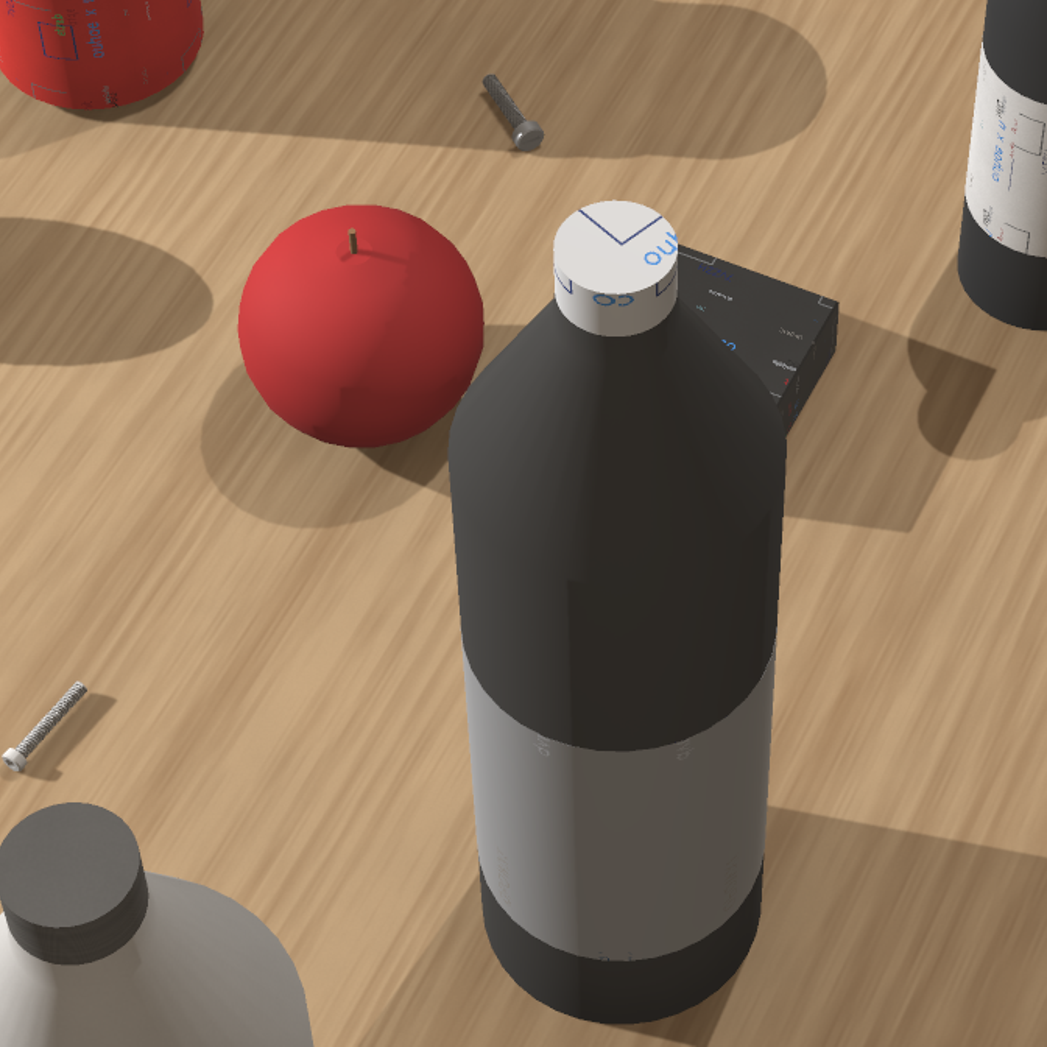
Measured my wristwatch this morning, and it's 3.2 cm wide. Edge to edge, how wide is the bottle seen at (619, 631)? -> My estimate is 8.4 cm.
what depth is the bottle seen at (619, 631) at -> Approximately 84.2 cm.
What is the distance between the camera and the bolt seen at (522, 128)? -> 122.5 cm from the camera.
